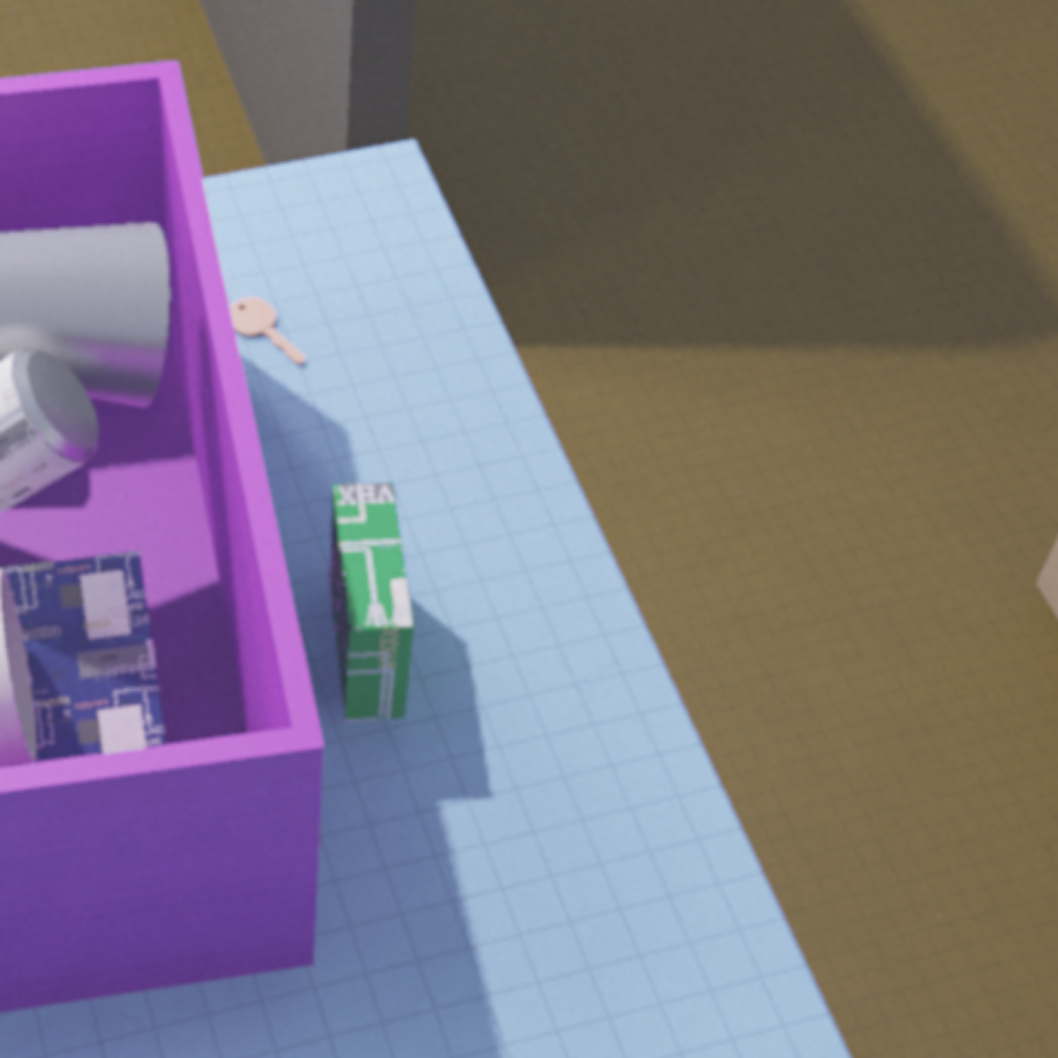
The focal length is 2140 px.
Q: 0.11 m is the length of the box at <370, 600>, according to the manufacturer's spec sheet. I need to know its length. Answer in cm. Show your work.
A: Physical size ~ 11.0 cm (as stated)
Answer: 11.0 cm
